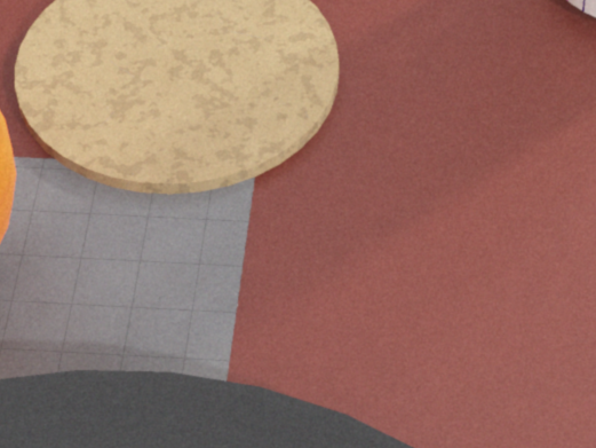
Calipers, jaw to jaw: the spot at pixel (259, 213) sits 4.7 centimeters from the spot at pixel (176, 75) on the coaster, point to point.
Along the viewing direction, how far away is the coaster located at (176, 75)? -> 53.2 centimeters
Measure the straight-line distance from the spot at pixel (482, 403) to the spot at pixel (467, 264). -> 4 centimeters
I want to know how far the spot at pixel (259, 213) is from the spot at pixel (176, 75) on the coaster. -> 4.7 centimeters
